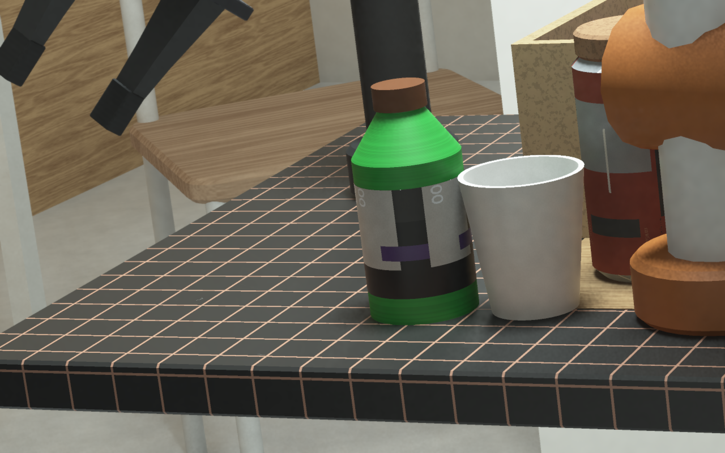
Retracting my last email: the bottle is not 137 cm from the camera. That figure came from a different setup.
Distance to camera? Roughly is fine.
Its depth is about 142 cm.

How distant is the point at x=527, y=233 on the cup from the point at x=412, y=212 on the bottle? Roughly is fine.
Just about 7 cm.

